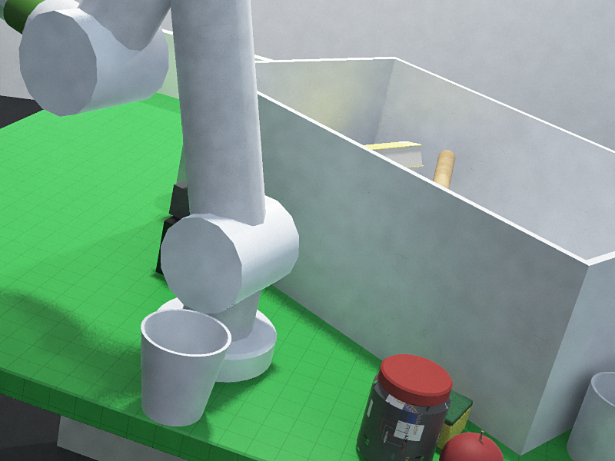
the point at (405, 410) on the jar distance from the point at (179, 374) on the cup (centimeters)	21
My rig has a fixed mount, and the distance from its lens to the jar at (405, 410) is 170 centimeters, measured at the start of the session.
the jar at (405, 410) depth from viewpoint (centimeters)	170
